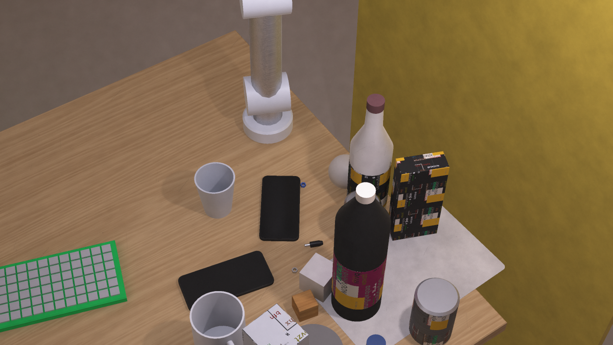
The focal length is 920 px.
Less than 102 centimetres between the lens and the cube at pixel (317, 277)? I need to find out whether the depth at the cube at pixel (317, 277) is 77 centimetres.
no
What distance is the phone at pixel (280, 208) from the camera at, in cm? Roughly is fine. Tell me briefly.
The phone at pixel (280, 208) sits 174 centimetres from the camera.
